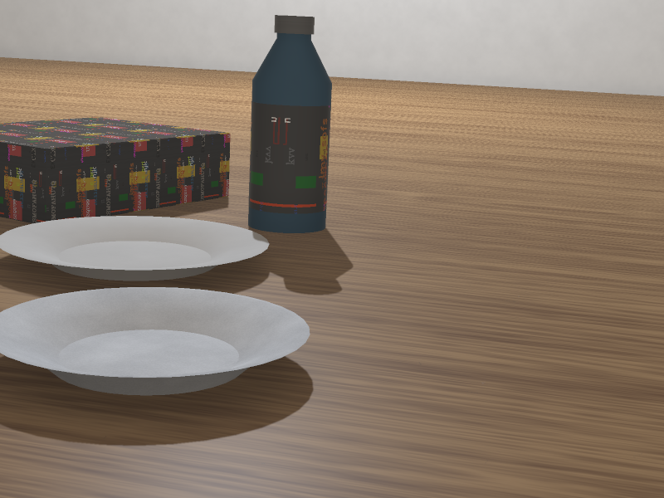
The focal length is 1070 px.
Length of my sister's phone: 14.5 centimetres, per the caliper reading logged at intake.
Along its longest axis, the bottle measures 16.2 centimetres.
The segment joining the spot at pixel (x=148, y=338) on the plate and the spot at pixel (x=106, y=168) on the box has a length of 34.7 centimetres.
